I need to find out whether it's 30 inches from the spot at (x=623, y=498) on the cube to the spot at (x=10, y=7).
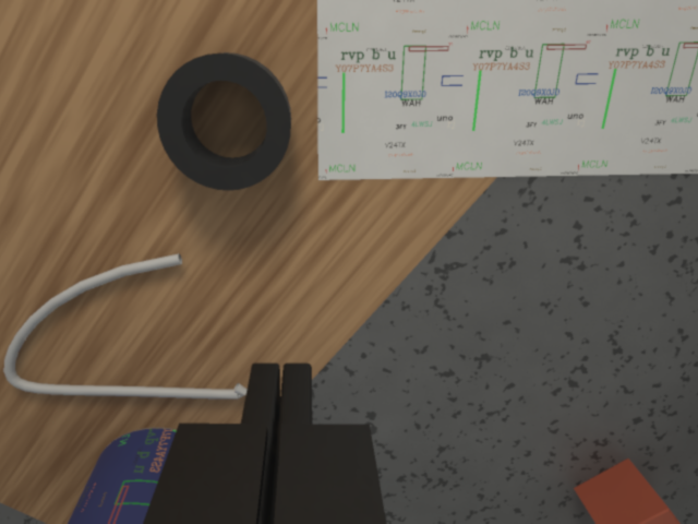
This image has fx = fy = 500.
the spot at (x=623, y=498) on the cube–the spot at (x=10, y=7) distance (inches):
14.6
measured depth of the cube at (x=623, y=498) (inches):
11.2
